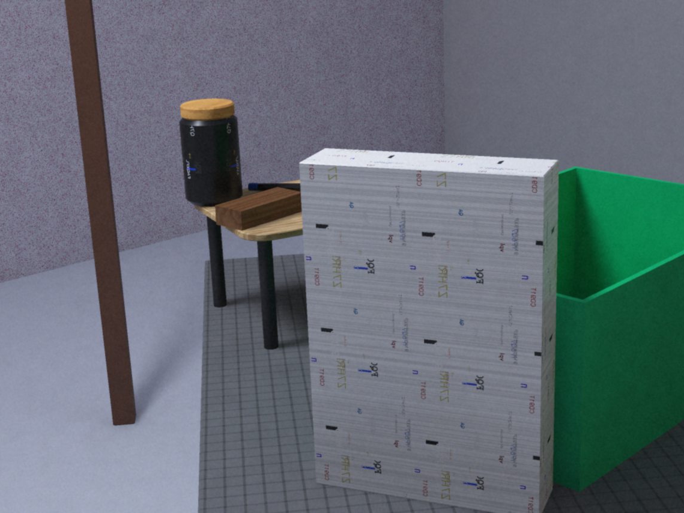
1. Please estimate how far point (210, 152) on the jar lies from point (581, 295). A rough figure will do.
48 cm
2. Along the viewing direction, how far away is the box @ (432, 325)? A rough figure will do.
89 cm
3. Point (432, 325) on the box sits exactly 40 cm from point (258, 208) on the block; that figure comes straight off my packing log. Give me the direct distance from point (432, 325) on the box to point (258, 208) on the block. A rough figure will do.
40 cm
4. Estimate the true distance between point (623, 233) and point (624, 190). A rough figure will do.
5 cm
